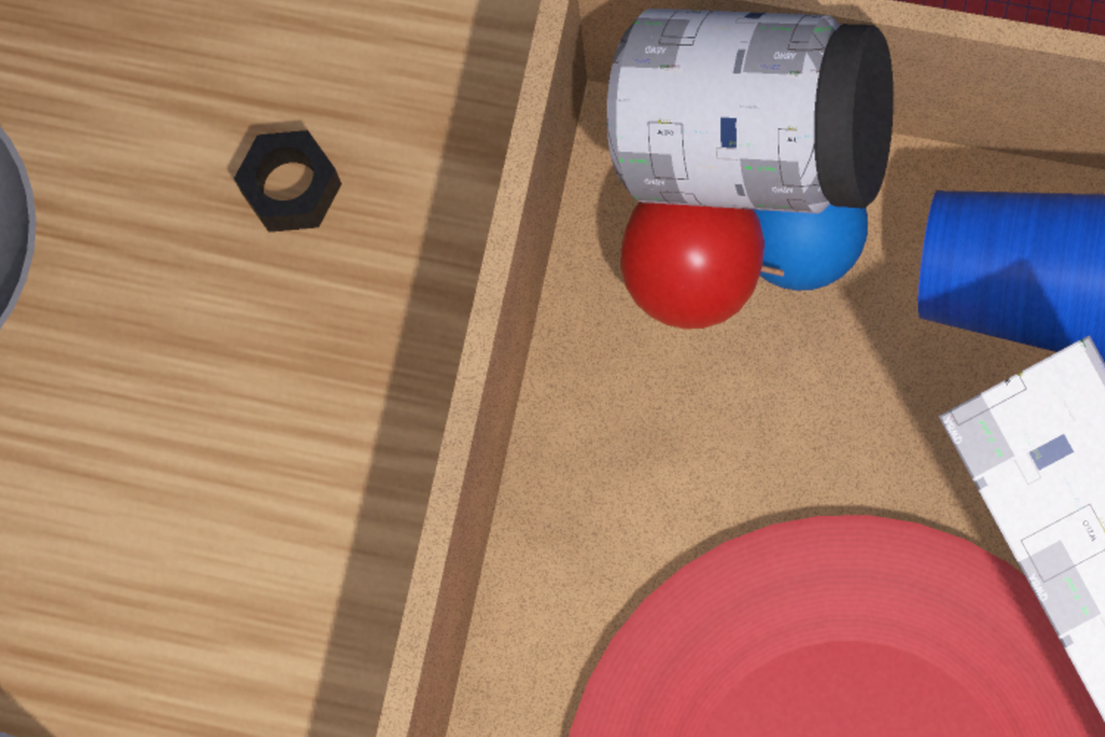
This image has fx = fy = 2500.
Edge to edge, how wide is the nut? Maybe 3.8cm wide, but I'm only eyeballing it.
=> 3.9cm.
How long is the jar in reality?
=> 11.2cm.
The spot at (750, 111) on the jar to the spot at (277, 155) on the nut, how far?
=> 25.5cm.
